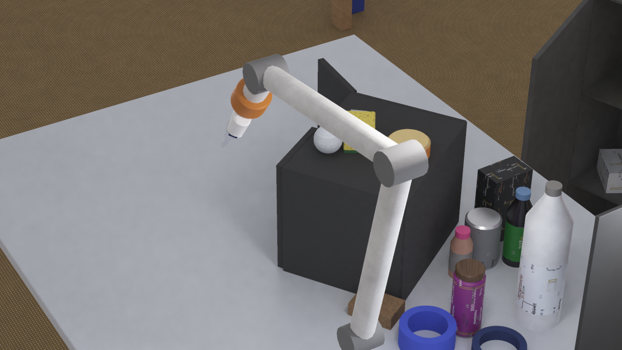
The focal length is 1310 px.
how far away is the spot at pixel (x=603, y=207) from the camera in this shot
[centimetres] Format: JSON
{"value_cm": 424}
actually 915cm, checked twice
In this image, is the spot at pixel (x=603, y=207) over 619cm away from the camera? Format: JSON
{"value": true}
